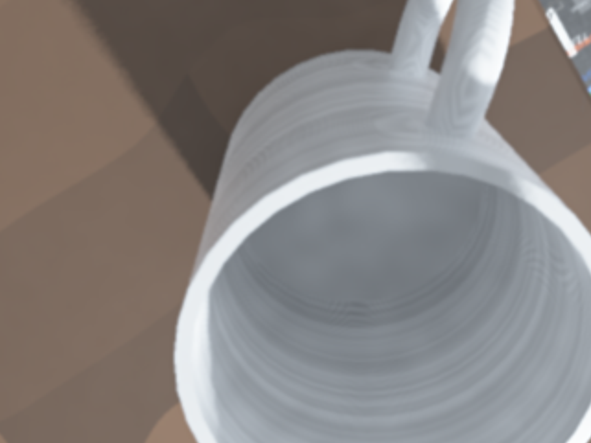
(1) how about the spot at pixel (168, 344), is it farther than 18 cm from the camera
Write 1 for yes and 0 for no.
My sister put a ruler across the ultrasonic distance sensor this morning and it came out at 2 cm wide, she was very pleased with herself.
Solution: 1.
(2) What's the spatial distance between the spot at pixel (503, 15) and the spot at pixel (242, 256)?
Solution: Approximately 11 cm.
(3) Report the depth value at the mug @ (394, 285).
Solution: Approximately 24 cm.
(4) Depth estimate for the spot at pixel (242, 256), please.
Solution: Approximately 22 cm.
